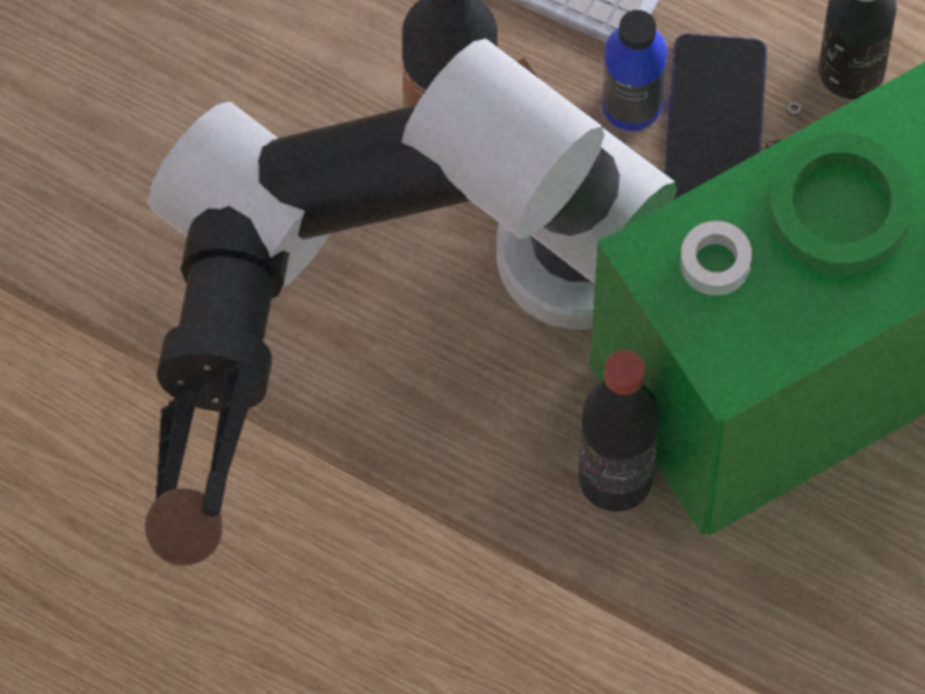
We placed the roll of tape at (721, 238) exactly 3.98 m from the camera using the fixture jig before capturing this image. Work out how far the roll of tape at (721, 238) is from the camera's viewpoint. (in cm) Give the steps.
Depth ~ 398.0 cm, as given
No estimate is needed, so the answer is 398.0 cm.
